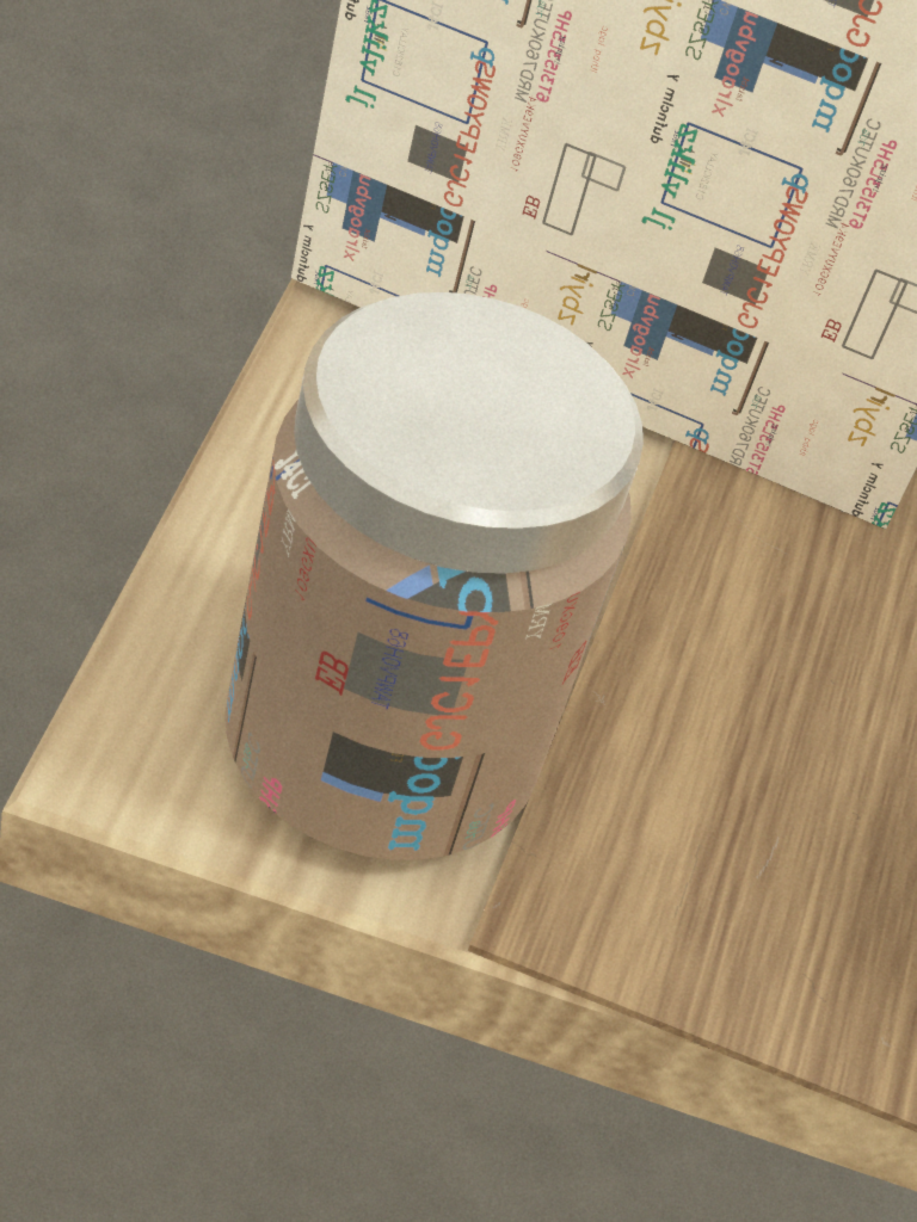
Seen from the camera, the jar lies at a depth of 35.1 centimeters.
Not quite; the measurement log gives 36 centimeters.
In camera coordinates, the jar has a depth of 36 centimeters.
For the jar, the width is 6.6 centimeters.
